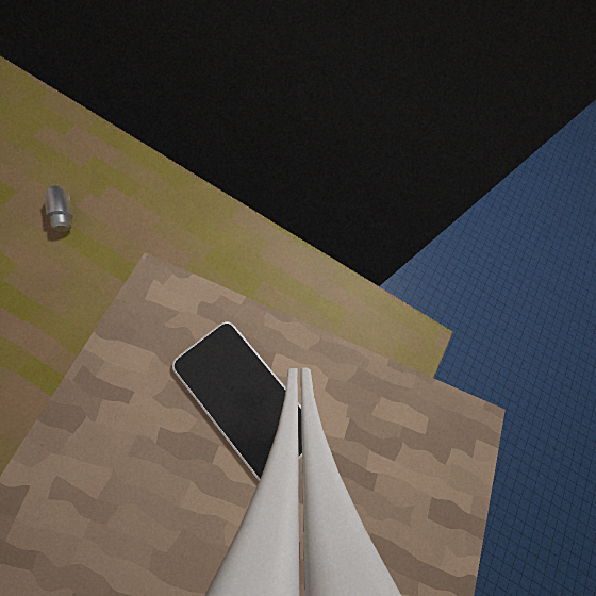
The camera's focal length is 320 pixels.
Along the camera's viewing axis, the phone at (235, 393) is 303 millimeters out.
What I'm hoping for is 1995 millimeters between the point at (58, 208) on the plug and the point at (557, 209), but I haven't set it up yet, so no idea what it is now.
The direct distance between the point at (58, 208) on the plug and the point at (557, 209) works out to 1908 millimeters.
